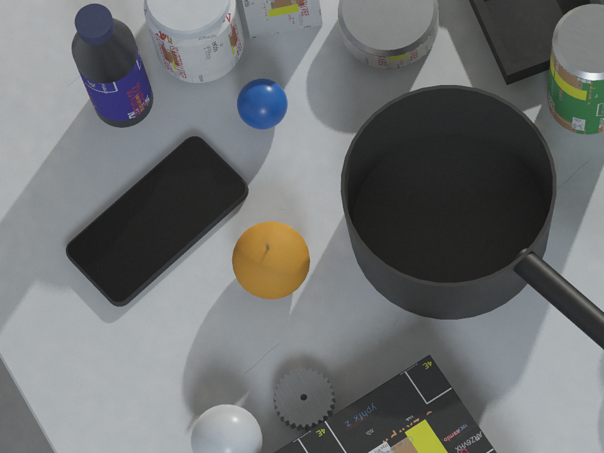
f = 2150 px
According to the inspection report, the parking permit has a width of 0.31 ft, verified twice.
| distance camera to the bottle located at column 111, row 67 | 6 ft |
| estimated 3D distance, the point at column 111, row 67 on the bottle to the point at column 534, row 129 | 1 ft |
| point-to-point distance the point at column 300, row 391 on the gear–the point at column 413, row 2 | 1 ft |
